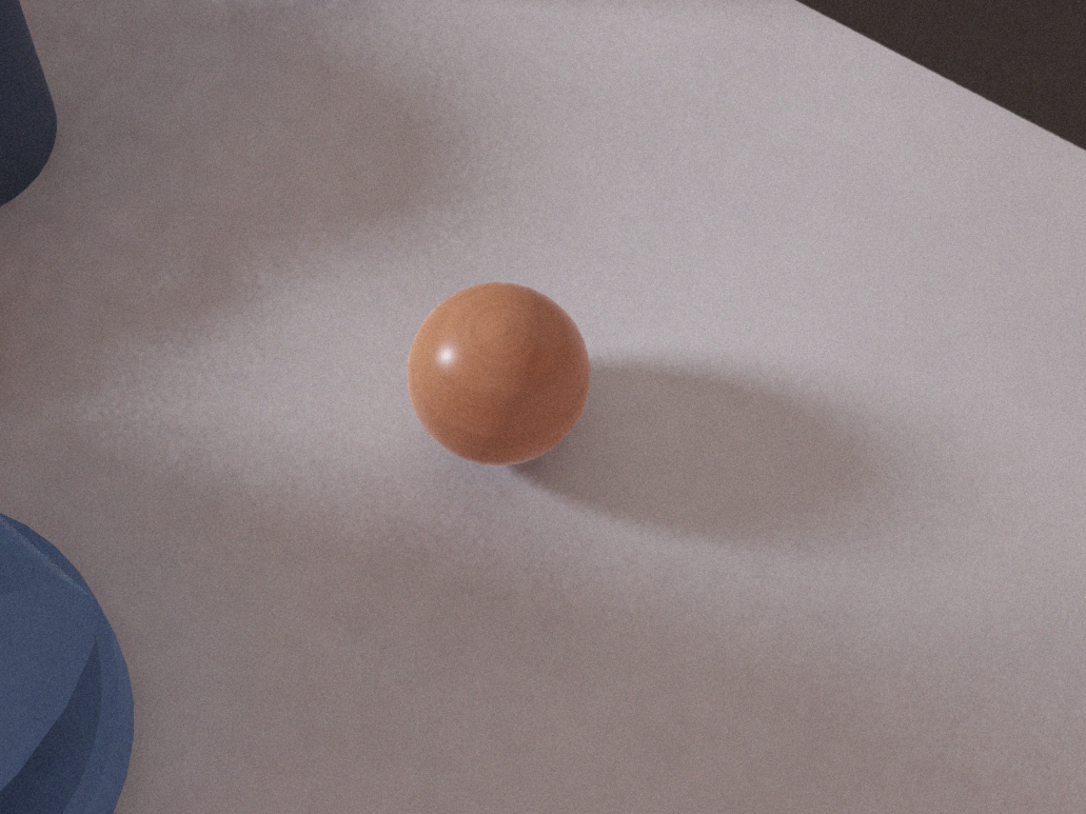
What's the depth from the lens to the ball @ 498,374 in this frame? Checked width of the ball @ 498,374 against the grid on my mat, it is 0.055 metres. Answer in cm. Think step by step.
Actual size ≈ 5.5 cm (as stated)
Edges: (433, 438), (563, 309)
Size in pixels = √((563 − 433)² + (438 − 309)²) = 183 px
Focal length ≈ 1700 px
Distance from the camera = focal length × actual size ÷ size in pixels = 1700 × 5.5 ÷ 183 = 51.1 cm
